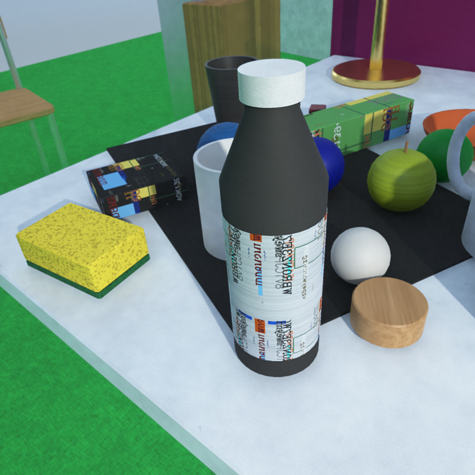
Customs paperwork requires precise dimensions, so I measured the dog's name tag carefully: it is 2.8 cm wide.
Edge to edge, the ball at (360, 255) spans 4.1 cm.
